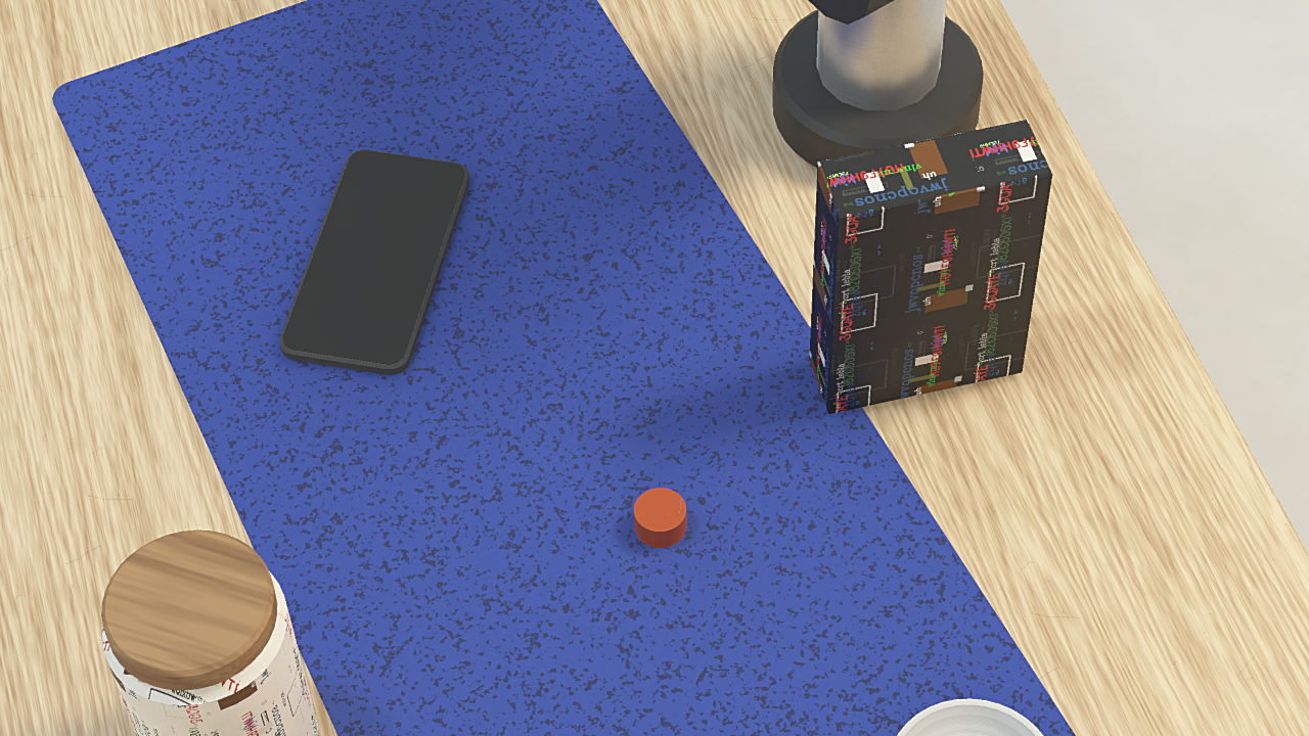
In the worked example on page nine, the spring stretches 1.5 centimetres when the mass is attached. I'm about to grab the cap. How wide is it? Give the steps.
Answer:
Depth ≈ 122.9 cm
Opposite edges: (634, 517), (685, 517)
Apparent size = 685 - 634 = 51 px
Focal length ≈ 2540 px
Physical size = depth · apparent size / focal length = 122.9 · 51 / 2540 = 2.5 cm
